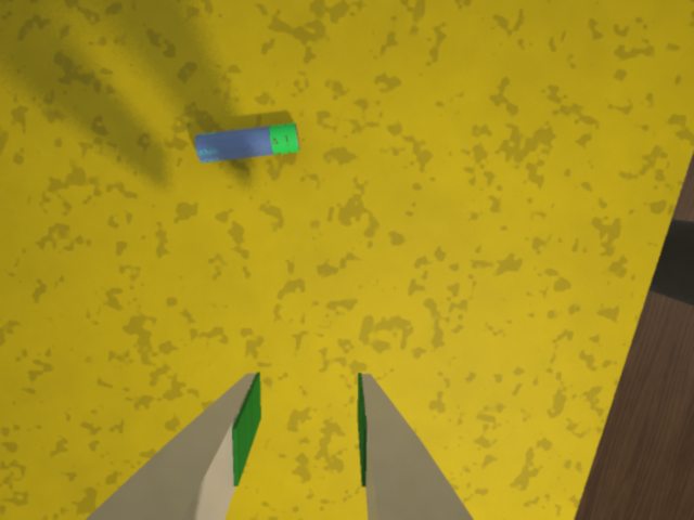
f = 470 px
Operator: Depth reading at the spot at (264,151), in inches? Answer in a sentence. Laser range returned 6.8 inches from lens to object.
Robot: The distance between the lens and the spot at (264,151) is 6.8 inches.
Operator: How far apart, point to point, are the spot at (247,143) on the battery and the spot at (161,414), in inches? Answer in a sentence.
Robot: From the spot at (247,143) on the battery to the spot at (161,414) it is 4.7 inches.
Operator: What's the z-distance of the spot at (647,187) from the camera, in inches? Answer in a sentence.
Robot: Measured from the camera, the spot at (647,187) is 7.4 inches away.
